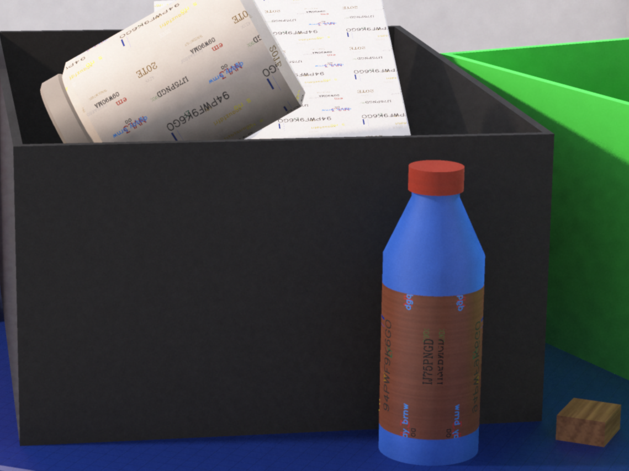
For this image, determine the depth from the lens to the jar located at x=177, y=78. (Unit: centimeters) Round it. Approximately 116 centimetres.
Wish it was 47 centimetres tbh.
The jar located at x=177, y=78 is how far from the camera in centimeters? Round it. 116 centimetres from the camera.
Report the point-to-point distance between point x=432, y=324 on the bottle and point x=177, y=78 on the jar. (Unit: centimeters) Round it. The distance is about 20 centimetres.
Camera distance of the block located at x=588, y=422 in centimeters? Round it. 117 centimetres.
